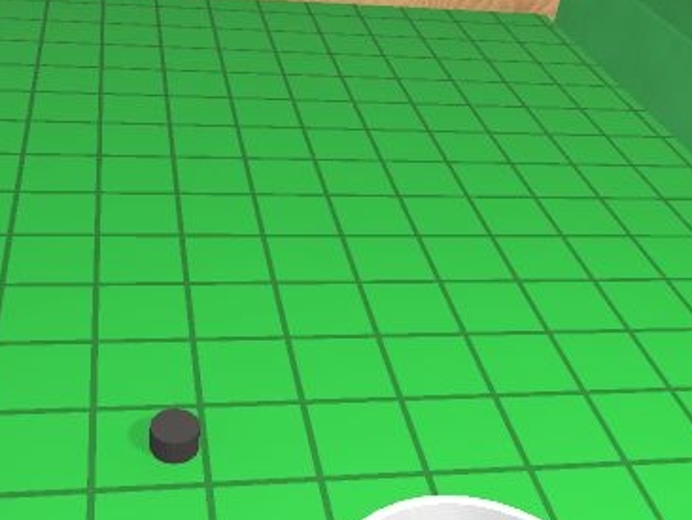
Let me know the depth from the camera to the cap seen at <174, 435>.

That's 38.6 centimetres.

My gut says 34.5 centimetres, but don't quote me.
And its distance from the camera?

I'd say 38.6 centimetres.

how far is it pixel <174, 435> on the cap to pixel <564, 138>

Roughly 45.6 centimetres.

